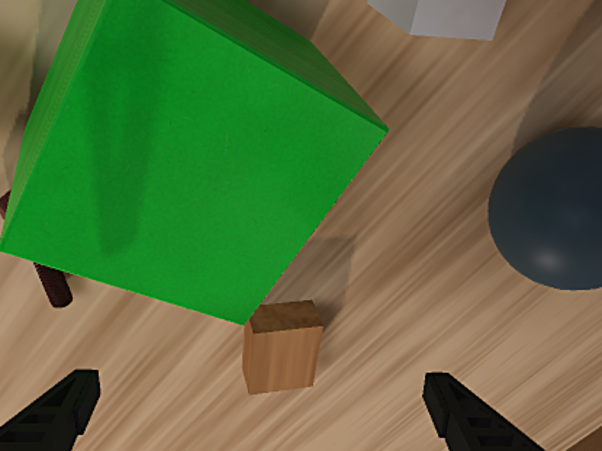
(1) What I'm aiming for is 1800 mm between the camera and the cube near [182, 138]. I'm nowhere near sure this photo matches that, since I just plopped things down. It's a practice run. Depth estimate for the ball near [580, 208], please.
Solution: 185 mm
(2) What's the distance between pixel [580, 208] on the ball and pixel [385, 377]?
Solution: 138 mm
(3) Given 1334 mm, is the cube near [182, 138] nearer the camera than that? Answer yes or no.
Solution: Yes
